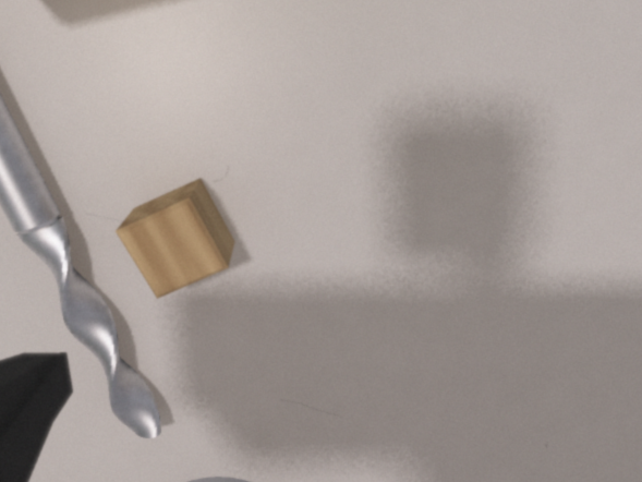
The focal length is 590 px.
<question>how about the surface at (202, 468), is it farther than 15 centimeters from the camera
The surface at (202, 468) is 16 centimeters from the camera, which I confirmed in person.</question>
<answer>yes</answer>
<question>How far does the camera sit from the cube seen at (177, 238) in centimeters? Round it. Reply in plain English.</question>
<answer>The distance from the camera to the cube seen at (177, 238) is 12 centimeters.</answer>
